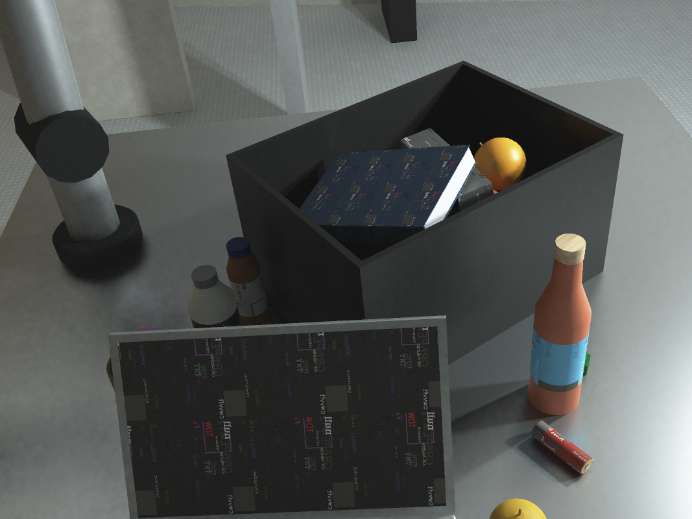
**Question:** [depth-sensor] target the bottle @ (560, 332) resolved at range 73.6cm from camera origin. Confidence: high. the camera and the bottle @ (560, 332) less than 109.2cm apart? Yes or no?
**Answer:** yes

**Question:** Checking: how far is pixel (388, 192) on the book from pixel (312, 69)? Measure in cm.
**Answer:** 240.6cm

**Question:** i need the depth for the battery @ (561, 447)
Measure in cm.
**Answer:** 75.7cm

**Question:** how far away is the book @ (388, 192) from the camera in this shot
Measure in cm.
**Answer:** 85.5cm

